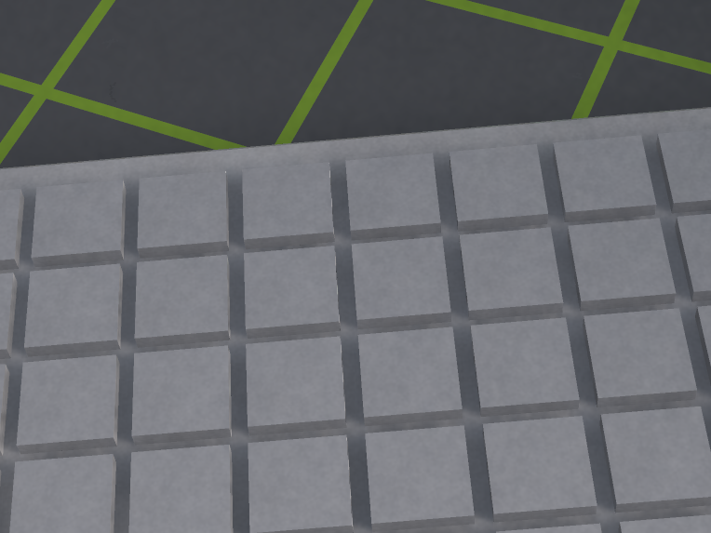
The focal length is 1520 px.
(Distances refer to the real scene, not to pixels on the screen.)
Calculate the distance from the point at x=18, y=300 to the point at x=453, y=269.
7.7 cm
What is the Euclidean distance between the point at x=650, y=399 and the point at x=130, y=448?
8.5 cm
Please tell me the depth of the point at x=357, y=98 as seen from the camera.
30.9 cm
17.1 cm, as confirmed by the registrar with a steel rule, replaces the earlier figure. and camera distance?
17.1 cm
